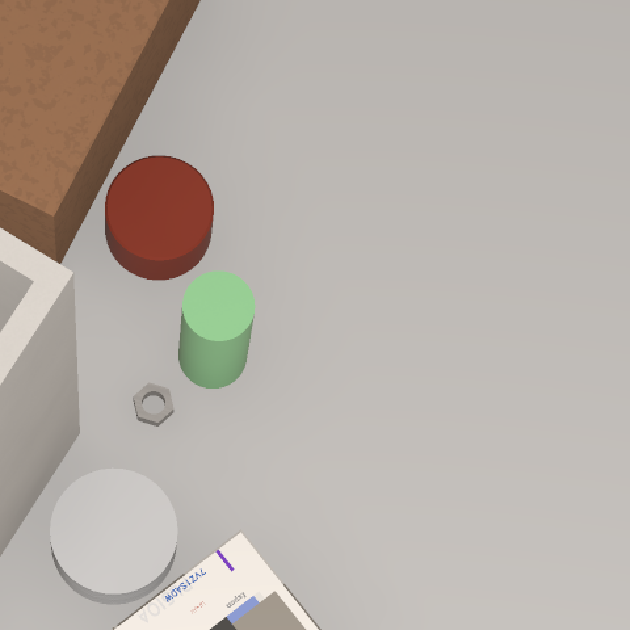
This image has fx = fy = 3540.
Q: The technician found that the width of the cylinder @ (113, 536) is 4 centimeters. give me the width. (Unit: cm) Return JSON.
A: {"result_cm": 4}
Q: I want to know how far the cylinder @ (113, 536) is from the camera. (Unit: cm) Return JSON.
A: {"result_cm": 113}
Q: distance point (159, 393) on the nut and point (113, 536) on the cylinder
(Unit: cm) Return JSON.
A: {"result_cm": 5}
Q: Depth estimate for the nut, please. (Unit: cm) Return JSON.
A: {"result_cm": 115}
